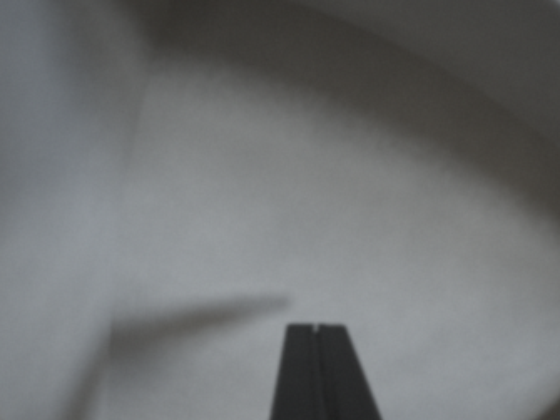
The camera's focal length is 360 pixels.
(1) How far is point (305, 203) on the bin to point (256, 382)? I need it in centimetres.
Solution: 6.8 centimeters
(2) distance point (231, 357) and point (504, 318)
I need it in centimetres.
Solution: 9.5 centimeters
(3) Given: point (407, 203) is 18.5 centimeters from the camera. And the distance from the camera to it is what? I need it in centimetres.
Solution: 18.5 centimeters
